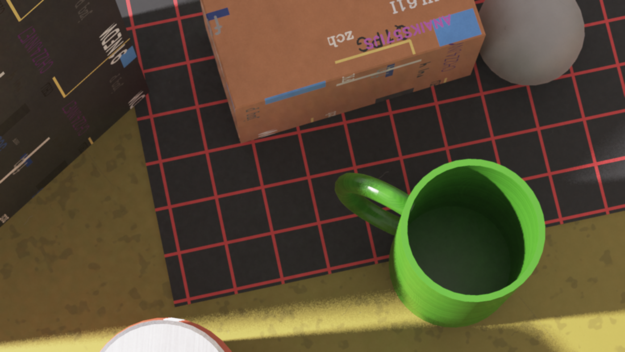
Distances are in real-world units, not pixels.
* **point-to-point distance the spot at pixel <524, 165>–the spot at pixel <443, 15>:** 11 centimetres
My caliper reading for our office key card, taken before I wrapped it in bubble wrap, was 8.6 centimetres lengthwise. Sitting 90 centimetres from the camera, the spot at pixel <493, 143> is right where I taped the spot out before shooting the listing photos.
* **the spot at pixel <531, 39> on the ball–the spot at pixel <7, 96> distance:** 27 centimetres
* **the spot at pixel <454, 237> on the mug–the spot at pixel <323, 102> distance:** 10 centimetres
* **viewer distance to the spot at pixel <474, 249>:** 88 centimetres
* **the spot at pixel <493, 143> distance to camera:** 90 centimetres
